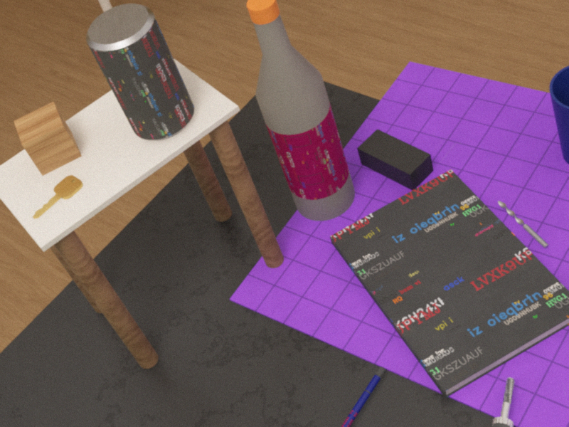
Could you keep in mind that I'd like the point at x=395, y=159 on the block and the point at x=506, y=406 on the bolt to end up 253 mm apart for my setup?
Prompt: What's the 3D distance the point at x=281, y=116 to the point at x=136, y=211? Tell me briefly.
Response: Looks like 1292 mm.

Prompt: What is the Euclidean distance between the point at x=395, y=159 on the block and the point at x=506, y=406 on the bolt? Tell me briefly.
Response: Close to 346 mm.

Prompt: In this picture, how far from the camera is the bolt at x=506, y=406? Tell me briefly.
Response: Looks like 846 mm.

